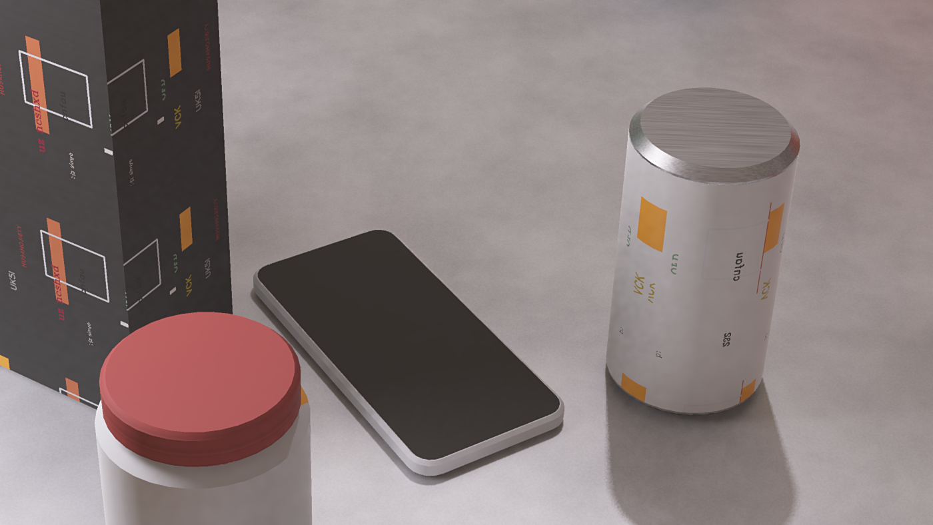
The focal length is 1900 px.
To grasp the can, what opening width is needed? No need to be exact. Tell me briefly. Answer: Around 0.06 m, I'd say.
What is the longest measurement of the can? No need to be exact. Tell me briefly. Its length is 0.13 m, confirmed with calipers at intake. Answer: The stated value is 0.13 m.
